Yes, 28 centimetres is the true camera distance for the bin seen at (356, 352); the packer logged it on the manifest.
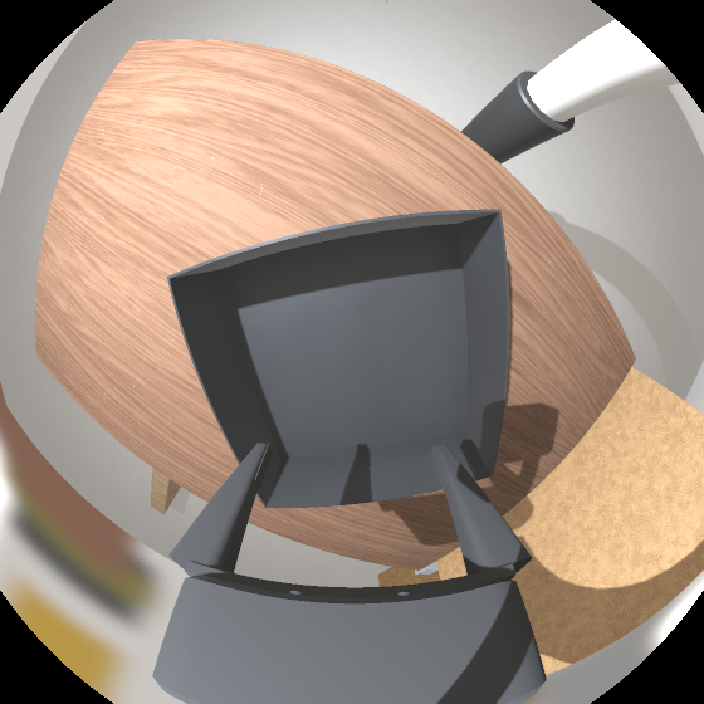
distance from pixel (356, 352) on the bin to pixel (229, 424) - 14.9 centimetres
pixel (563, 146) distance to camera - 83.3 centimetres
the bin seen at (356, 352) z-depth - 28 centimetres
